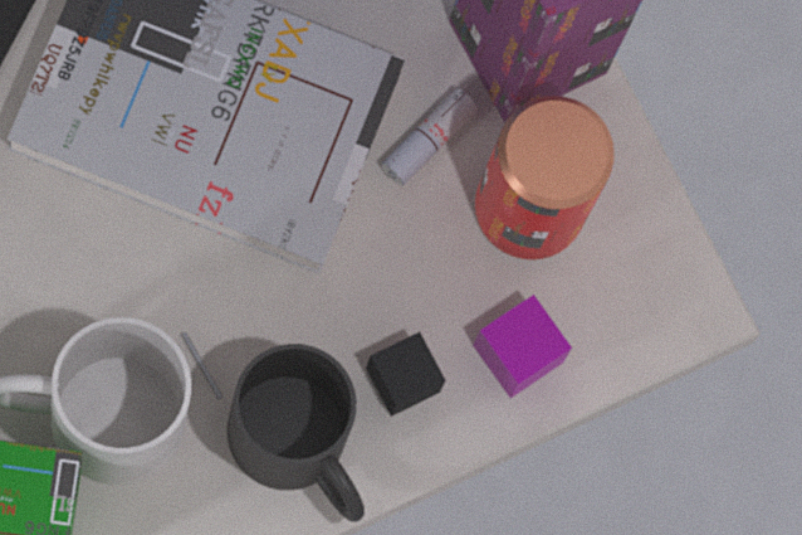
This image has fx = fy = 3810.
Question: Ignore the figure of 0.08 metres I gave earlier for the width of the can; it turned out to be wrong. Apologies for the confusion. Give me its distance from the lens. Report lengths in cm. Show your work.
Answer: True size ≈ 6.4 cm
Edges: (493, 152), (595, 203)
Size in the image = sqrt((595 - 493)^2 + (203 - 152)^2) = 114 px
Depth = focal length * true size / size in the image = 3810 * 6.4 / 114 = 213.9 cm
